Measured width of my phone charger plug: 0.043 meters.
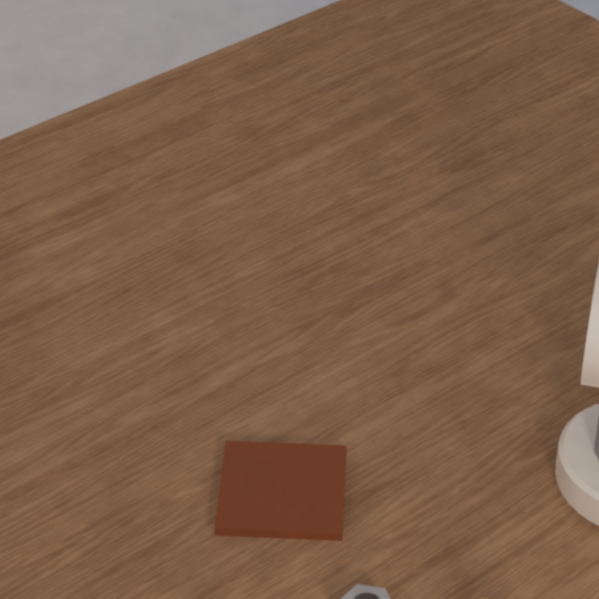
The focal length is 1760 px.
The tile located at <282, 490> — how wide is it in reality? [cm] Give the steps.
Distance ≈ 146.8 cm
Edges: (219, 487), (344, 493)
Span in pixels = √((344 − 219)² + (493 − 487)²) = 125 px
Actual span = distance × span in pixels / focal length = 146.8 × 125 / 1760 = 10.4 cm
